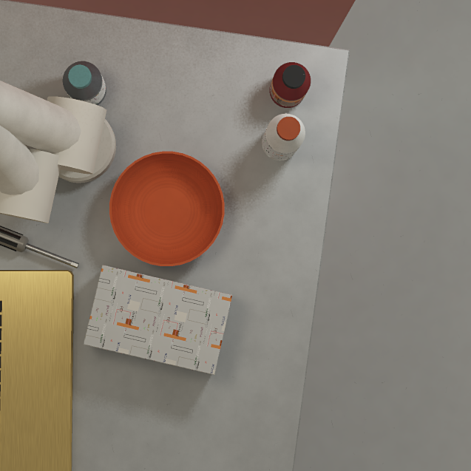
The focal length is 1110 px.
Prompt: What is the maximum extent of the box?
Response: ~18 cm

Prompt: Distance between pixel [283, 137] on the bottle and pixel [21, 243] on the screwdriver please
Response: ~40 cm

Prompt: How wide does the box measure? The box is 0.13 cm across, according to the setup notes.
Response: It looks closer to 11 cm, so I'd double-check that 0.13 cm.

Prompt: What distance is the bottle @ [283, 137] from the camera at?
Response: ~141 cm

